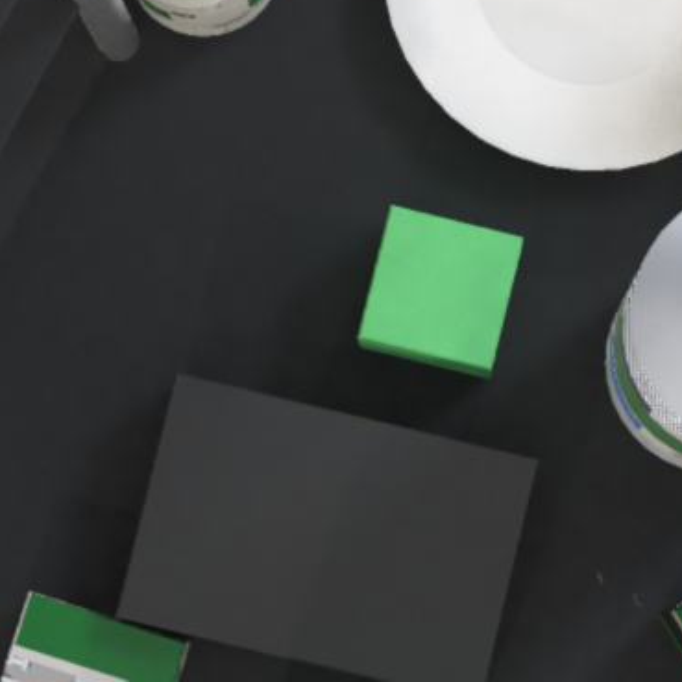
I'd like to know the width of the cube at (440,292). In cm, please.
Roughly 5 cm.
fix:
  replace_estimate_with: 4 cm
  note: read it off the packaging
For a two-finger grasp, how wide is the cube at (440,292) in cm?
4 cm wide.
